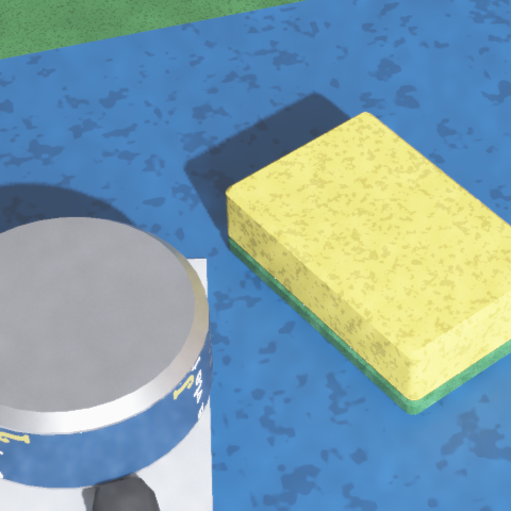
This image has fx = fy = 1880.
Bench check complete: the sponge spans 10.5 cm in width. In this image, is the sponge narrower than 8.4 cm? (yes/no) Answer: No.
